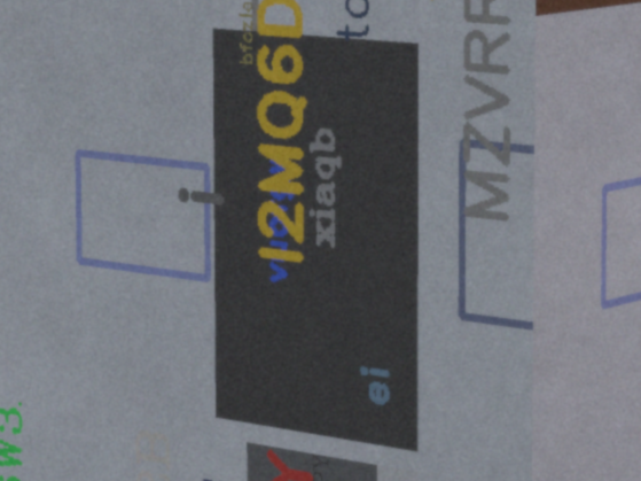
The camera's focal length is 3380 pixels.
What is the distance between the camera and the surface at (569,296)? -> Approximately 304mm.
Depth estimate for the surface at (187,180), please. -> 323mm.
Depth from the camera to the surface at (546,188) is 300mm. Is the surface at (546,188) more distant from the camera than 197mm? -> yes
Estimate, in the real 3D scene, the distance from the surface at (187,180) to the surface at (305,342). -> It comes to 20mm.
